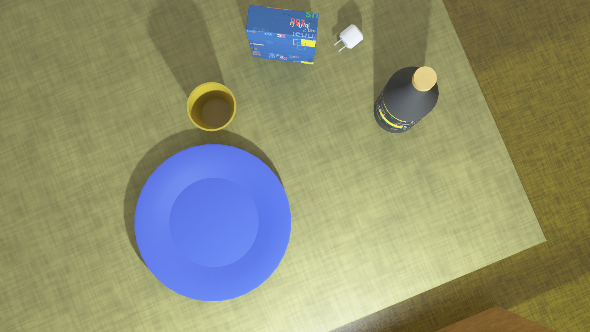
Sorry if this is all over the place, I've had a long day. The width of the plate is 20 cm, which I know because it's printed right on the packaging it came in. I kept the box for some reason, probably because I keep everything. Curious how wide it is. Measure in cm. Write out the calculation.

Actual span ≈ 20.0 cm (given)
No estimate is needed, so the answer is 20.0 cm.
